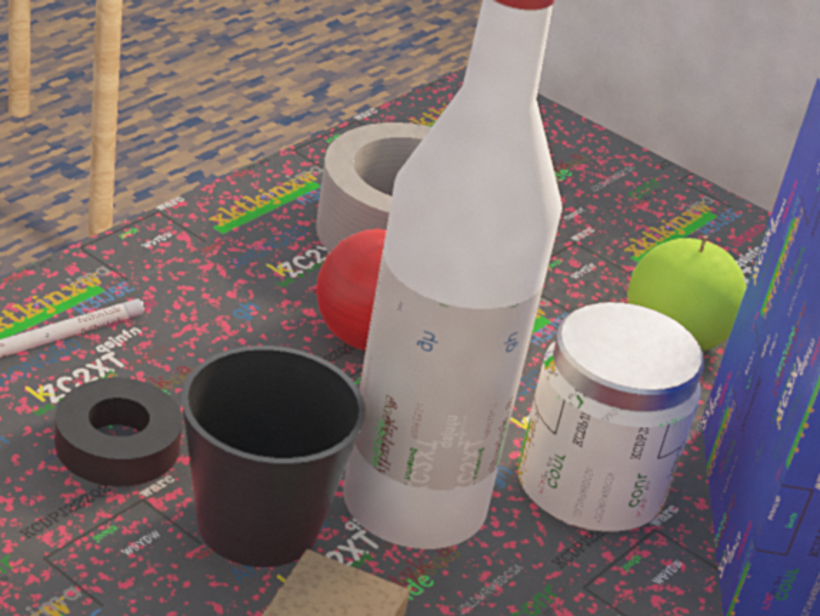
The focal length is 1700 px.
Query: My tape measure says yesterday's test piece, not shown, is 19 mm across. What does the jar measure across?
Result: 78 mm
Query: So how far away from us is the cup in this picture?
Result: 861 mm
